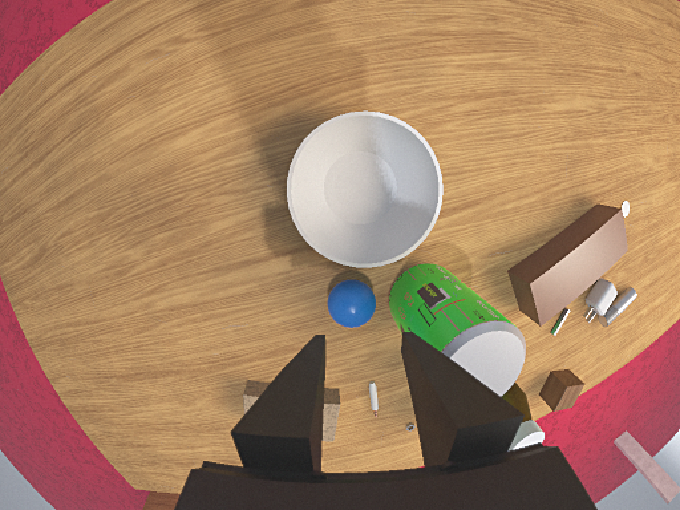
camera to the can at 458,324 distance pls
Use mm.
The camera sees the can at 458,324 at a depth of 158 millimetres.
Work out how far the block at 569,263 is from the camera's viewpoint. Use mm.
The block at 569,263 sits 232 millimetres from the camera.
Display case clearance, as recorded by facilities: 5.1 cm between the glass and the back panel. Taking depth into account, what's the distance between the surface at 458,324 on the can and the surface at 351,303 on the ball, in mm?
The straight-line distance between the surface at 458,324 on the can and the surface at 351,303 on the ball is 91 millimetres.
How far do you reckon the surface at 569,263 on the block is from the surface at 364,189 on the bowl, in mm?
Between the surface at 569,263 on the block and the surface at 364,189 on the bowl, the distance is 206 millimetres.
